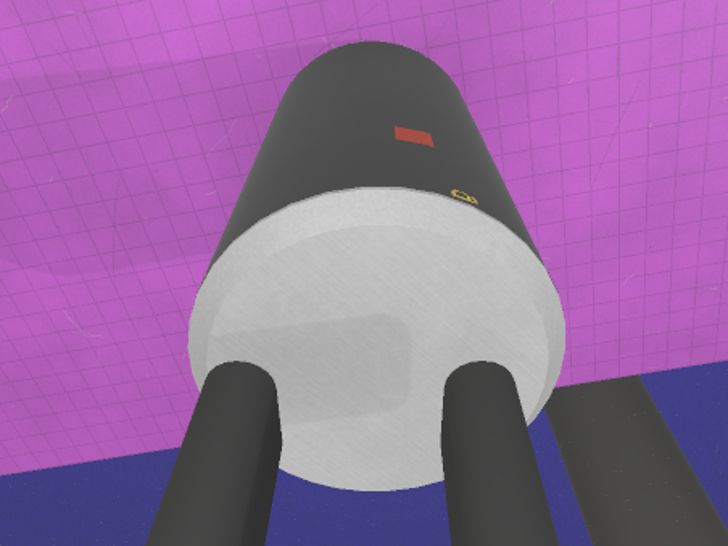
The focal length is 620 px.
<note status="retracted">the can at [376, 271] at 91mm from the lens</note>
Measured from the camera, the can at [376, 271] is 95mm away.
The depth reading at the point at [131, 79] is 201mm.
